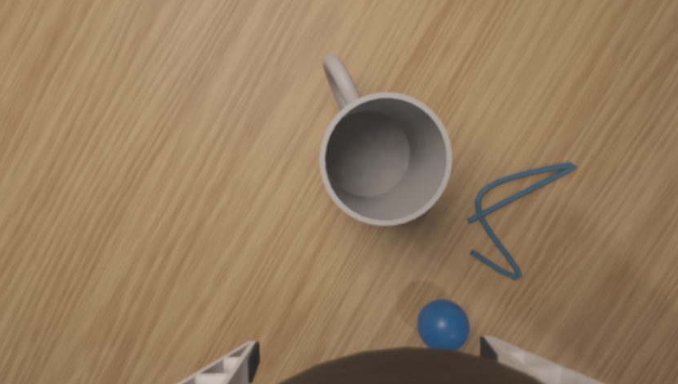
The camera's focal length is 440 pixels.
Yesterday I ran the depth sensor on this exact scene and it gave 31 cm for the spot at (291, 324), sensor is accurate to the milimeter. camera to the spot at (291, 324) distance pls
31 cm

